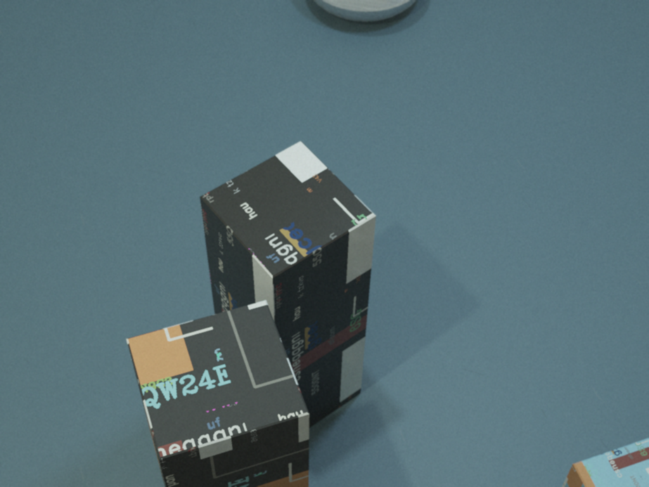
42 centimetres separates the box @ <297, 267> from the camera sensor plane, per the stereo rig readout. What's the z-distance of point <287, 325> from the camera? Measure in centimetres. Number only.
45
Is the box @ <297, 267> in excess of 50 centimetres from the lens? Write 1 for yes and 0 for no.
0
